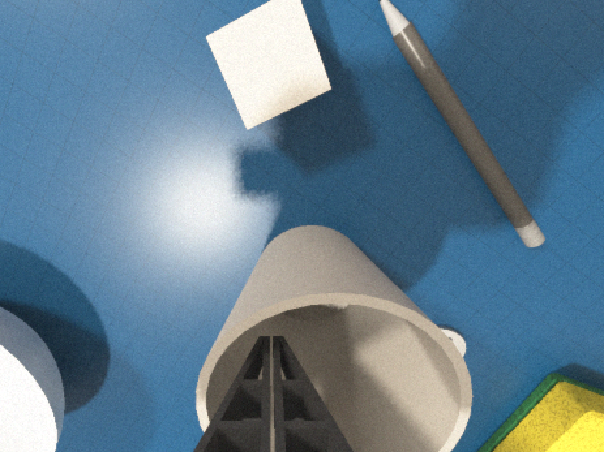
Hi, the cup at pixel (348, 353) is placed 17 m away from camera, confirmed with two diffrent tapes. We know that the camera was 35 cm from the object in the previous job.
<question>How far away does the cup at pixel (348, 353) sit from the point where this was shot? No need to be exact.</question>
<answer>That 17 m doesn't fit this picture. I'd estimate 17 cm.</answer>
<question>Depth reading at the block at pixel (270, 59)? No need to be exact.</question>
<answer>13 cm</answer>
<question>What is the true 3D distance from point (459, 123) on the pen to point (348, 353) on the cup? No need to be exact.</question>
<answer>11 cm</answer>
